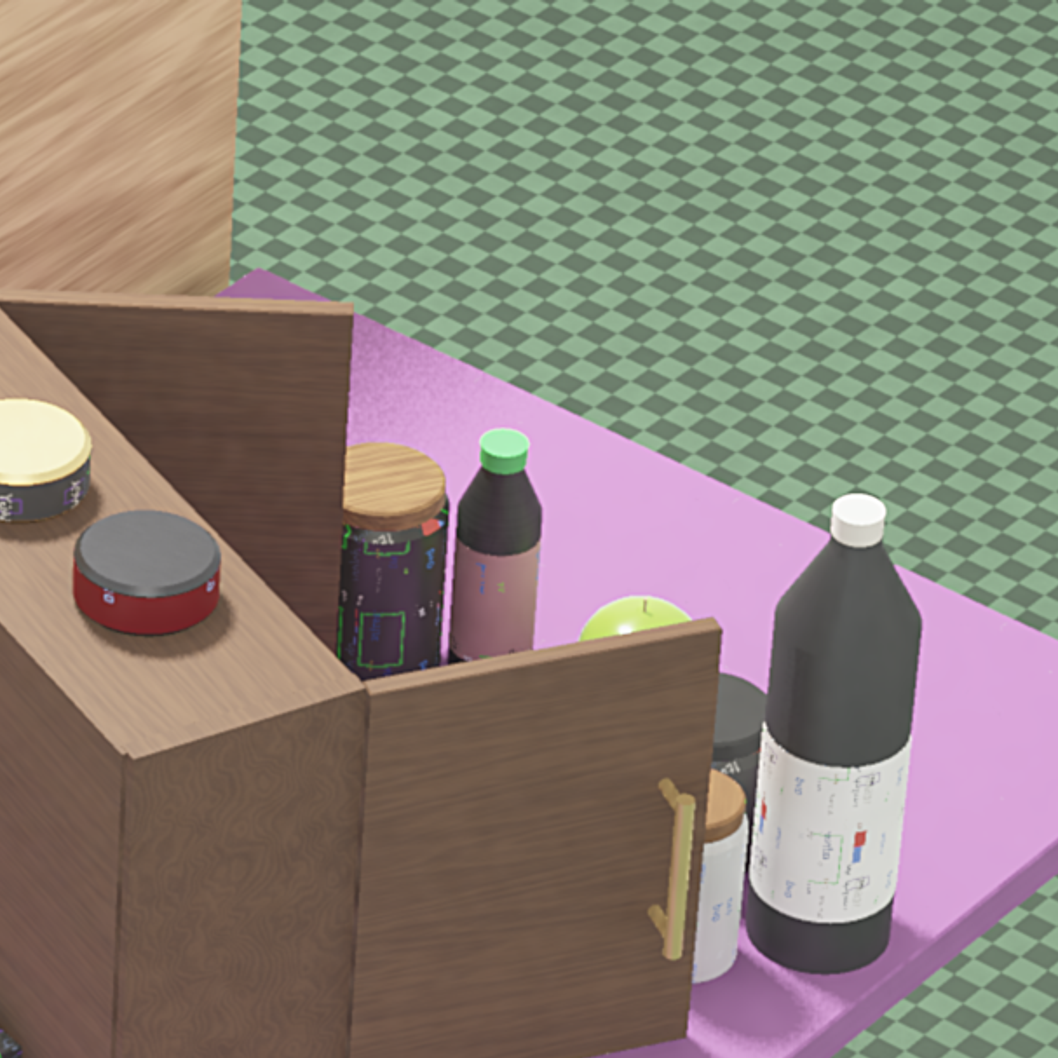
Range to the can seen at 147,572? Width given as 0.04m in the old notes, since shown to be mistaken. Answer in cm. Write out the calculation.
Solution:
Actual span: about 8.4 cm
Endpoints: (74, 572), (220, 572)
Apparent span = 220 - 74 = 146 px
Focal length: about 8690 px
Distance = focal length * actual span / apparent span = 8690 * 8.4 / 146 = 500.0 cm
